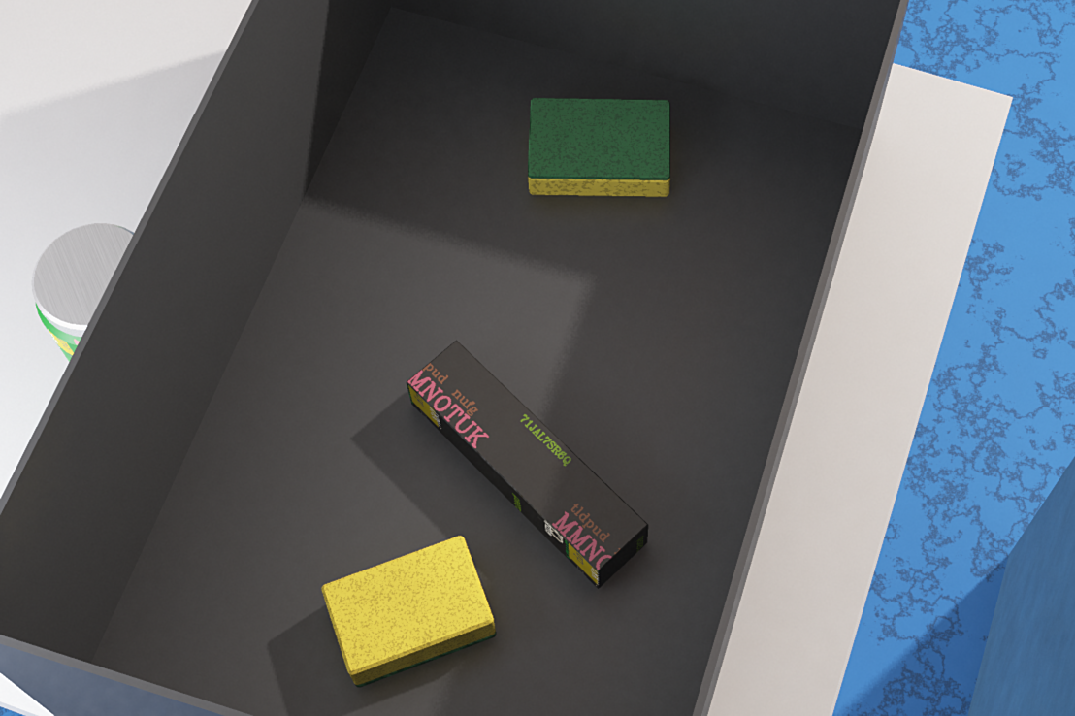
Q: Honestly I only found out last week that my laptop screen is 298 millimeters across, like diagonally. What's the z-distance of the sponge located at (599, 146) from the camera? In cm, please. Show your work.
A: Actual size ≈ 7.4 cm
Edges: (598, 195), (600, 99)
Apparent size = √((600 - 598)² + (195 - 99)²) = 96 px
Focal length ≈ 1670 px
Distance = focal length × actual size / apparent size = 1670 × 7.4 / 96 = 128.7 cm
